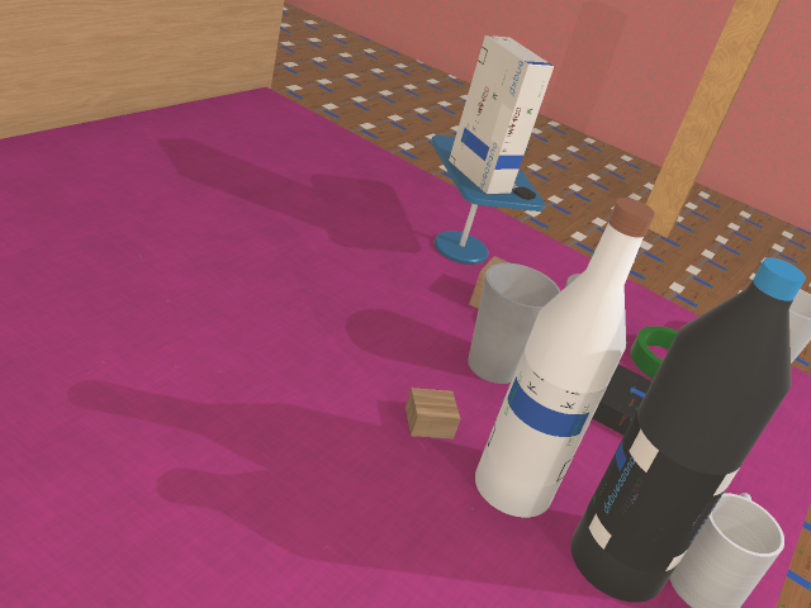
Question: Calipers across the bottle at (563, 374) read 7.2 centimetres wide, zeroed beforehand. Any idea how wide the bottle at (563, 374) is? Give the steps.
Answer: Real size = 7.2 cm (given)
There's nothing to calculate: the width is 7.2 cm.
